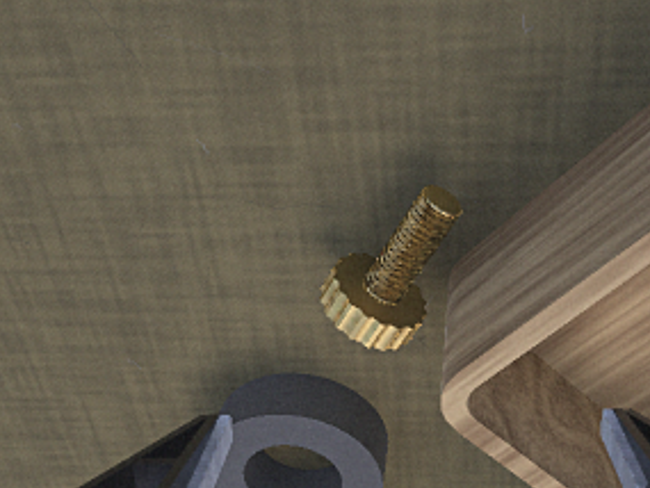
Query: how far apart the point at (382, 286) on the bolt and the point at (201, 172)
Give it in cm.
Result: around 5.8 centimeters
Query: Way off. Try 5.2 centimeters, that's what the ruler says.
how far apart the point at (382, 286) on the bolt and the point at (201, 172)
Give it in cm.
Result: 5.2 centimeters
